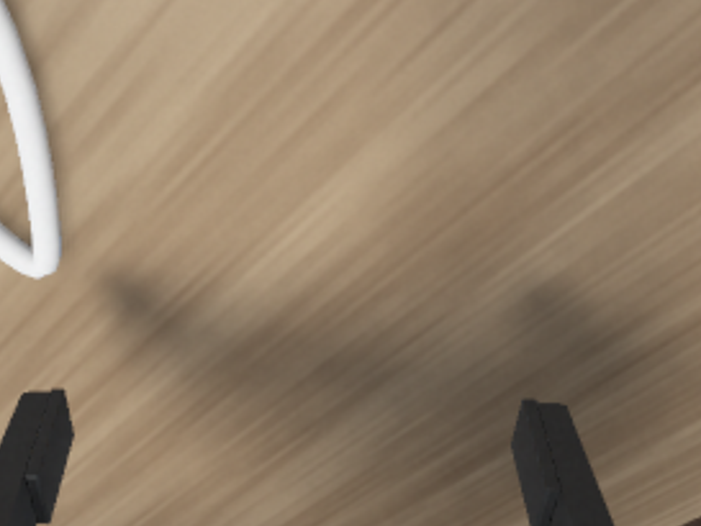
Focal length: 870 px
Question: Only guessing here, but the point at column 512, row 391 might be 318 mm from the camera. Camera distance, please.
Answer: 203 mm

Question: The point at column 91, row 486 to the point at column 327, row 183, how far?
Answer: 110 mm

